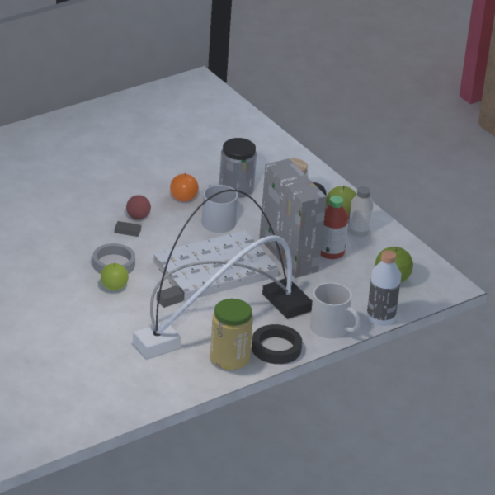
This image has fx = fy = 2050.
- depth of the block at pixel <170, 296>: 4.43 metres
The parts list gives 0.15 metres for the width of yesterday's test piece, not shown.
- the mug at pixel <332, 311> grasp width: 0.09 metres
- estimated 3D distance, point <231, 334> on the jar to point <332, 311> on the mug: 0.25 metres
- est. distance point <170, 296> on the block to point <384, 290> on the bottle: 0.46 metres
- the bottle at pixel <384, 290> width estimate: 0.06 metres
